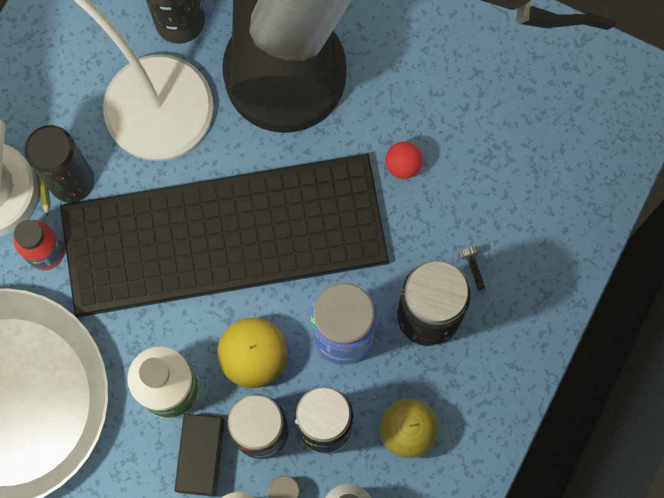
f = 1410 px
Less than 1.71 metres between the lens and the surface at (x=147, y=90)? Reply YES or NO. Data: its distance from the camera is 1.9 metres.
NO
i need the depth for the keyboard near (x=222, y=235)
1.94 metres
